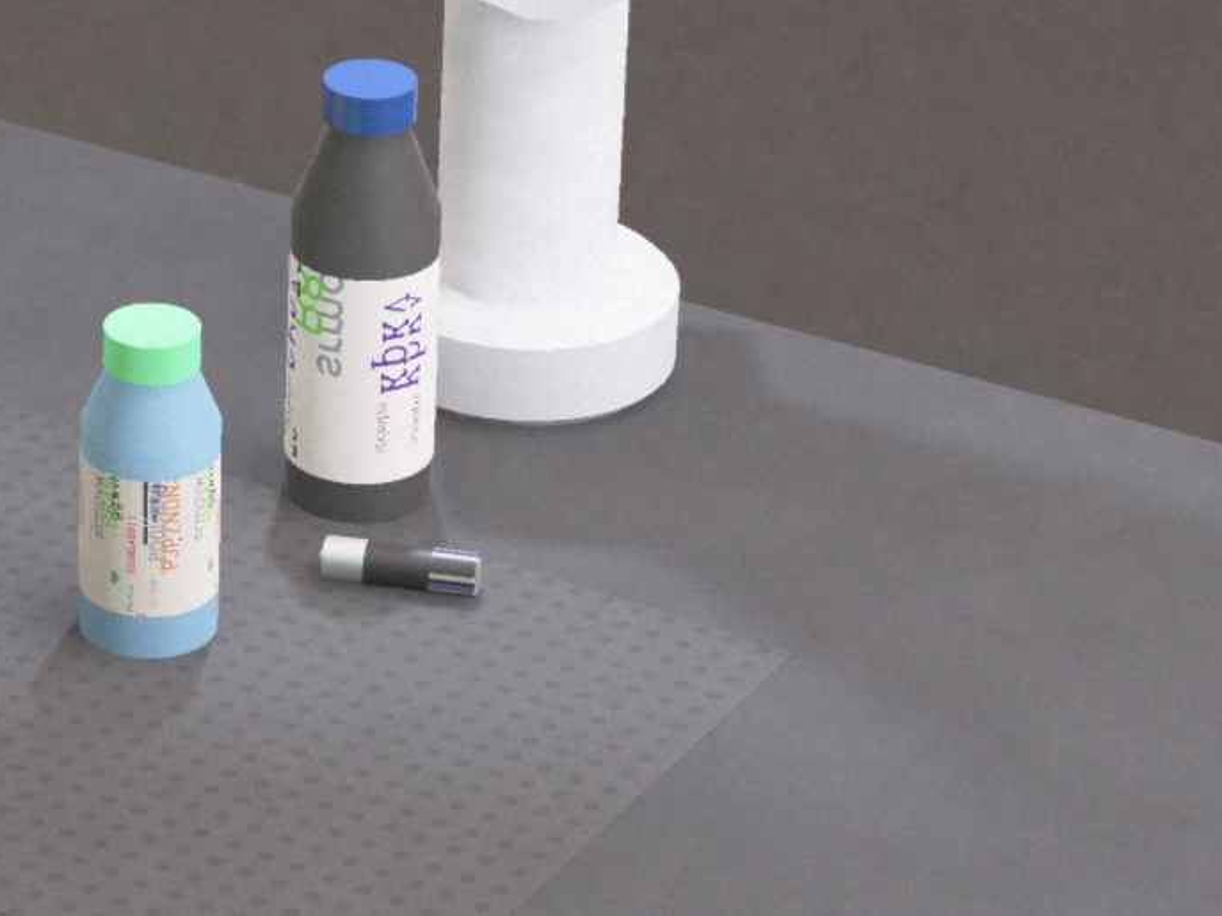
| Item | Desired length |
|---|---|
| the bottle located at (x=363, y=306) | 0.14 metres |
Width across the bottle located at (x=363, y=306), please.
0.05 metres
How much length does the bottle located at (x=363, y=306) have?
0.16 metres
